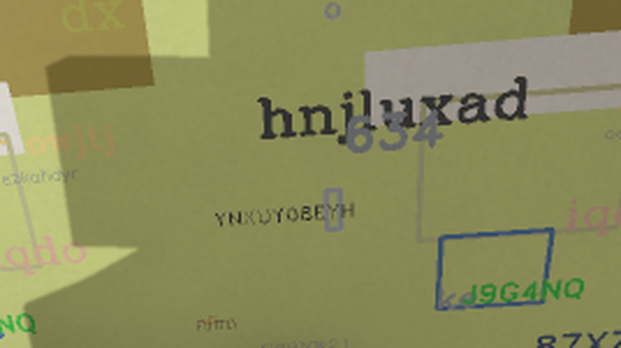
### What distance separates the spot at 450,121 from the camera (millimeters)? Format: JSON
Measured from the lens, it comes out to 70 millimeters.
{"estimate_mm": 70}

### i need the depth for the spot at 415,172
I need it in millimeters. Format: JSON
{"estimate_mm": 72}

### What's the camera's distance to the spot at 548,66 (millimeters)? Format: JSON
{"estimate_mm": 68}

